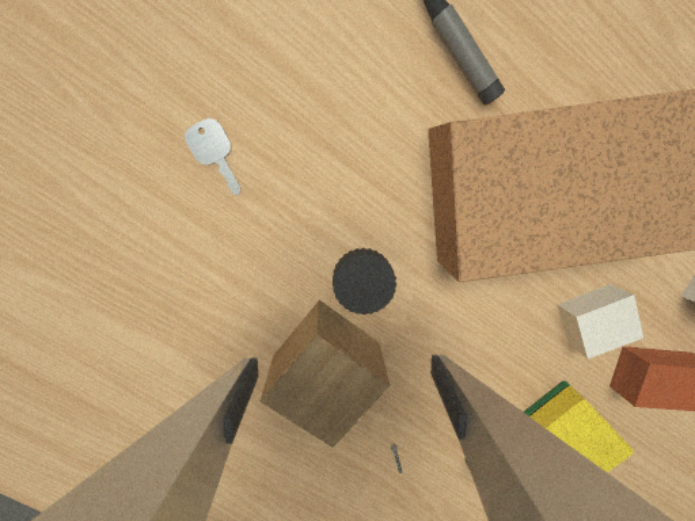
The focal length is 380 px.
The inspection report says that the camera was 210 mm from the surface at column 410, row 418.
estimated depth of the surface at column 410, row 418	210 mm
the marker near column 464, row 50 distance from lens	153 mm
